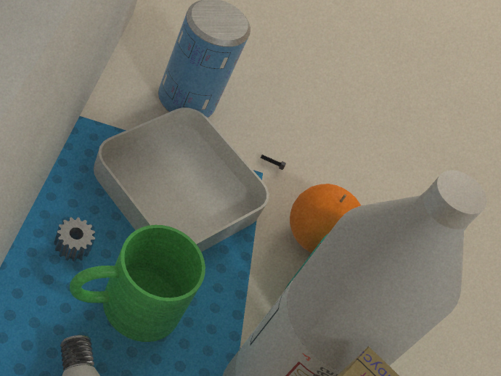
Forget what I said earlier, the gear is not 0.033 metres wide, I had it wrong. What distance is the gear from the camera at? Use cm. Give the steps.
Real span ≈ 3.2 cm
Edge pixels: (57, 233), (91, 245)
Span in pixels = √((91 − 57)² + (245 − 233)²) = 36 px
Focal length ≈ 810 px
Depth = focal length × real span ÷ span in pixels = 810 × 3.2 ÷ 36 = 72.0 cm
